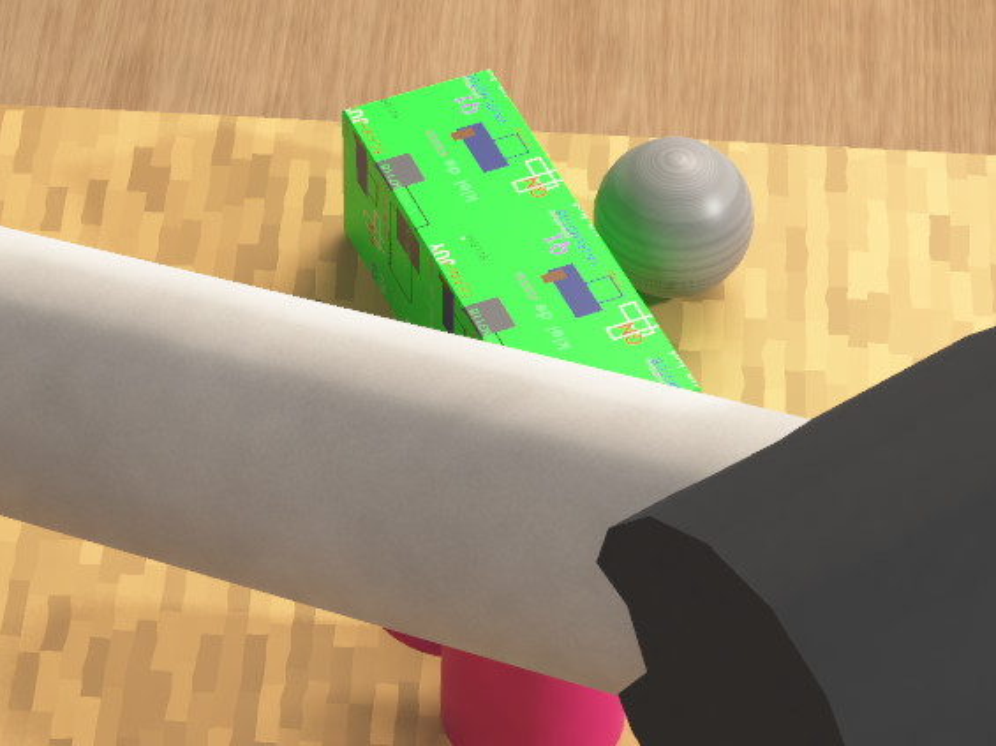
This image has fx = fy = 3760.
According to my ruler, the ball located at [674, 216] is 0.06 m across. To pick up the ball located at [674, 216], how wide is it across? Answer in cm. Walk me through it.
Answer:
Actual size = 6.0 cm (your figure)
Answer: 6.0 cm
